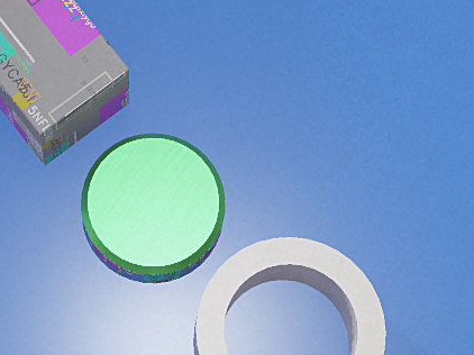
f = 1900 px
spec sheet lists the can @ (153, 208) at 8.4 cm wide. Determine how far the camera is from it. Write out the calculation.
Real size ≈ 8.4 cm (from the question)
Edge pixels: (81, 208), (225, 208)
Size in pixels = 225 - 81 = 144 px
Distance = focal length * real size / size in pixels = 1900 * 8.4 / 144 = 110.8 cm
